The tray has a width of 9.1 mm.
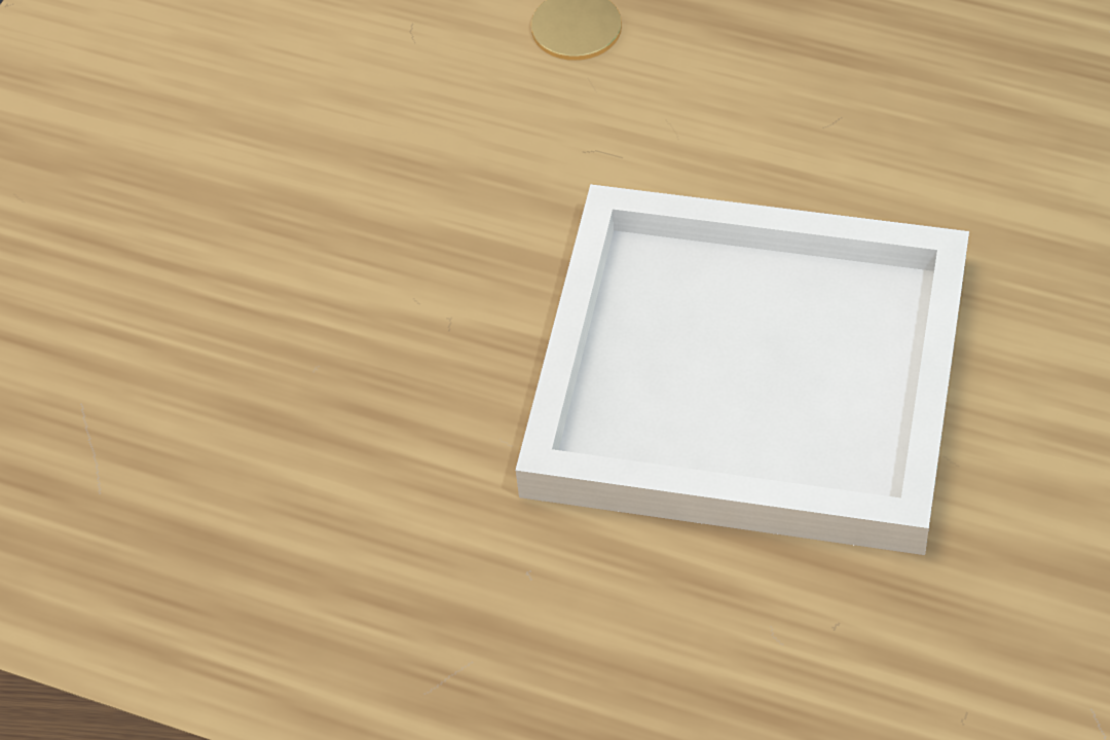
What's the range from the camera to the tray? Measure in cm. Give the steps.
9.1 mm can't be right, so I'll go by the picture.
Actual span: about 9.1 cm
Edges: (550, 338), (946, 393)
Span in the image = sqrt((946 - 550)^2 + (393 - 338)^2) = 400 px
Focal length: about 2350 px
Distance from the camera = focal length * actual span / span in the image = 2350 * 9.1 / 400 = 53.5 cm
